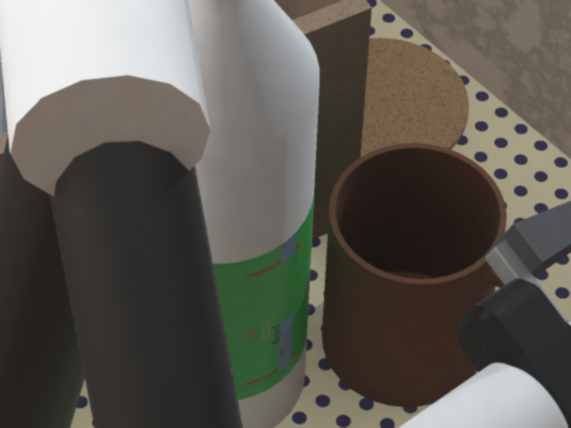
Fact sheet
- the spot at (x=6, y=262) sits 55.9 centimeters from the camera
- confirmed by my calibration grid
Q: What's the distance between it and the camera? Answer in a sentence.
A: That's given as 55.9 centimeters.
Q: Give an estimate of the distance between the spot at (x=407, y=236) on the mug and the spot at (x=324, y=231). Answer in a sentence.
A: It comes to 4.8 centimeters.
